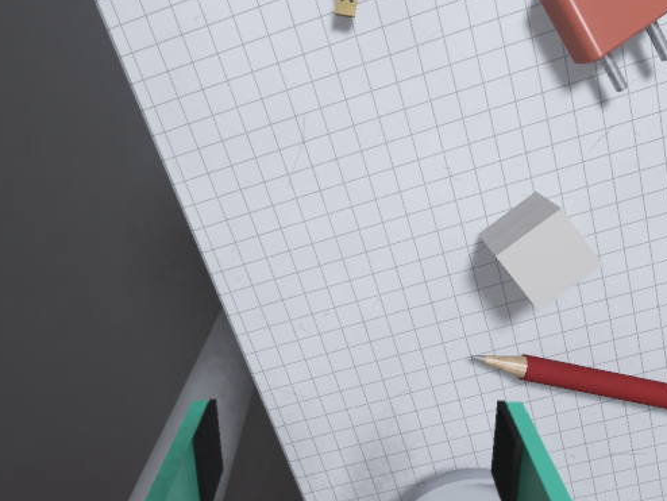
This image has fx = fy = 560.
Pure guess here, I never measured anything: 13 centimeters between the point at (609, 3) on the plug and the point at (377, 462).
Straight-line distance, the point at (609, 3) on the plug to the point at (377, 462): 23.1 centimeters.
